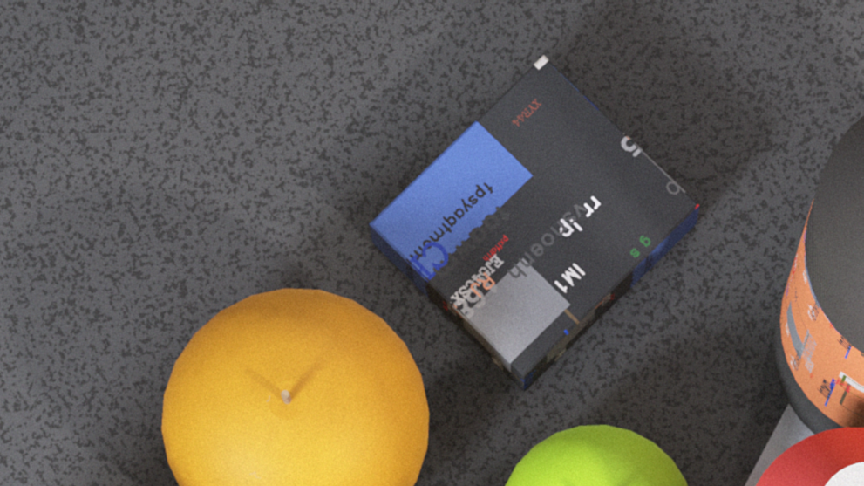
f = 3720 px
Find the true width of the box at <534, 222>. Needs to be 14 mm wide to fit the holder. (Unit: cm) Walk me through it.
Distance ≈ 119.4 cm
Opposite edges: (443, 311), (625, 133)
Span in the image = √((625 − 443)² + (311 − 133)²) = 255 px
Actual span = distance × span in the image / focal length = 119.4 × 255 / 3720 = 8.2 cm
